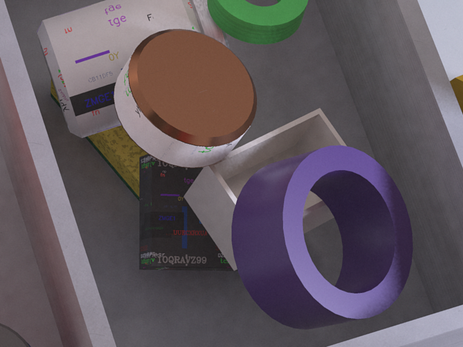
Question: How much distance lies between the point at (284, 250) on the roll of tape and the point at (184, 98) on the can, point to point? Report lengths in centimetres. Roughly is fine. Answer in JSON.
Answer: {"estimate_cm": 12}

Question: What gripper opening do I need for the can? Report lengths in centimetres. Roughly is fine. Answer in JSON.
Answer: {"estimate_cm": 8}

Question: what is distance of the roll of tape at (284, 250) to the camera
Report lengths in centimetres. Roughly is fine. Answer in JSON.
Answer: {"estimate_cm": 109}

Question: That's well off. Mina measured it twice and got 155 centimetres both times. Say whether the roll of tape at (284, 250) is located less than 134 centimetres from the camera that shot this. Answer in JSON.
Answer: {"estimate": false}

